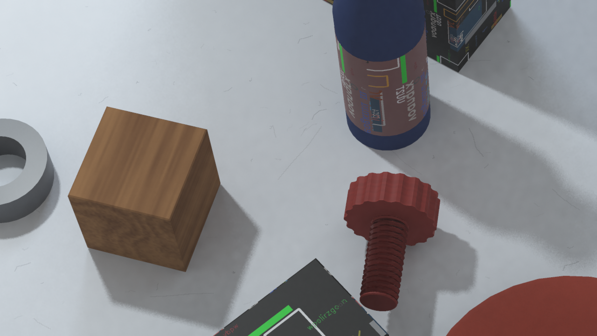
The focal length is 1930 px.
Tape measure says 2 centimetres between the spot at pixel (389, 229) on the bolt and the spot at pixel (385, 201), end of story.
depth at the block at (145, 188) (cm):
112
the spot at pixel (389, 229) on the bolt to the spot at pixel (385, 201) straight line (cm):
2
